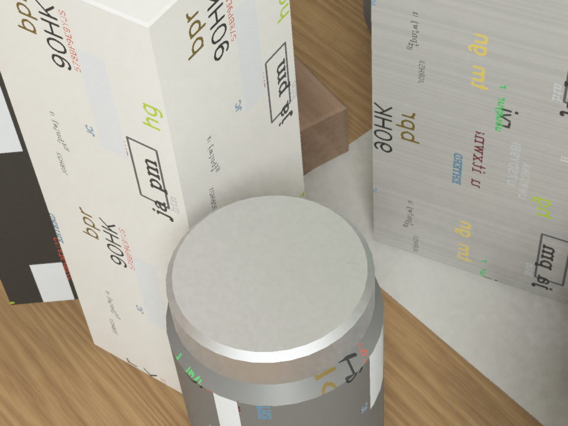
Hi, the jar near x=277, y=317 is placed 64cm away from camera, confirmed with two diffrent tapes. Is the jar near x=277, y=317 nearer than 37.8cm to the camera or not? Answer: No.
